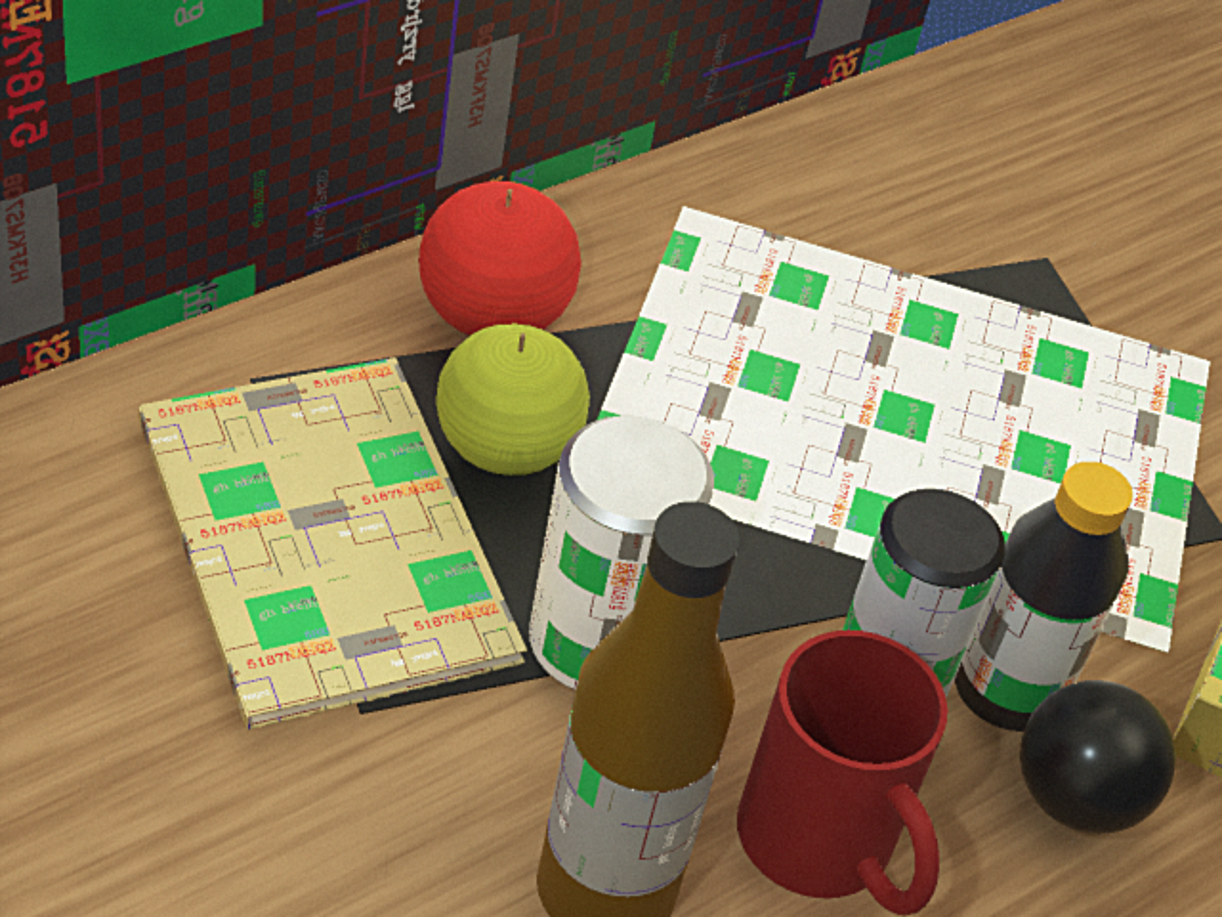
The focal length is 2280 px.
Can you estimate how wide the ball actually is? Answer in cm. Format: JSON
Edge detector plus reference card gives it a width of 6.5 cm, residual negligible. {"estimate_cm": 6.5}
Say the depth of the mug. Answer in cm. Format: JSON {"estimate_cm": 92}
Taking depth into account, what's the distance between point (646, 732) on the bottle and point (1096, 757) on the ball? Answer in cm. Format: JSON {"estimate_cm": 23.6}
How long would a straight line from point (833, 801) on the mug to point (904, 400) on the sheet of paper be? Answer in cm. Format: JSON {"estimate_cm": 31.5}
